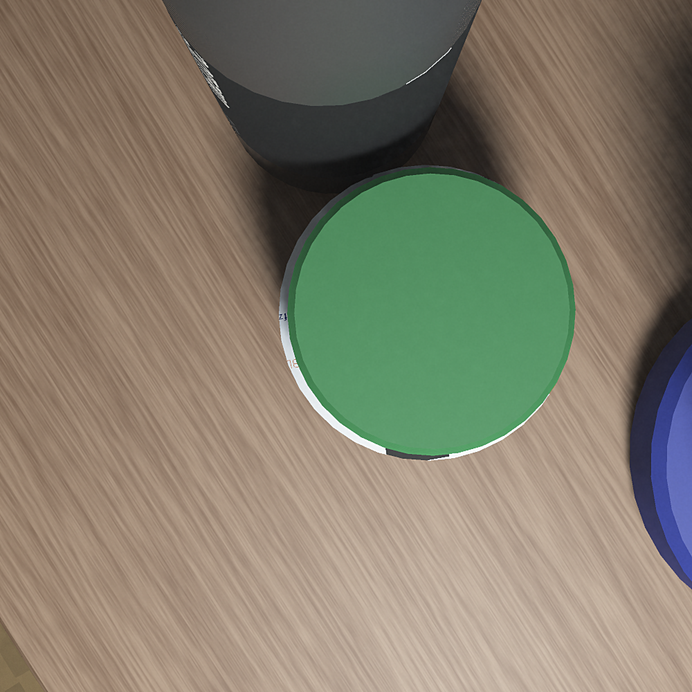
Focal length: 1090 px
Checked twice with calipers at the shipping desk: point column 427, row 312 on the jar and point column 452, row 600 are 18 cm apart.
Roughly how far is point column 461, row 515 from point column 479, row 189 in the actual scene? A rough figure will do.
18 cm
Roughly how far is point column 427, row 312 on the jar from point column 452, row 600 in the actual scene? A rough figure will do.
18 cm
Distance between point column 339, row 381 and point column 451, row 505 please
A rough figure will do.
15 cm
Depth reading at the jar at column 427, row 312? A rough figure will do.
38 cm
